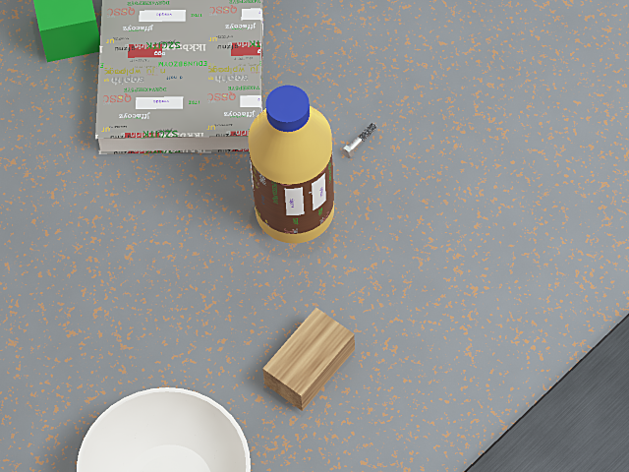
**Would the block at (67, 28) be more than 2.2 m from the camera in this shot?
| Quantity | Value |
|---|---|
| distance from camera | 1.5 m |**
no

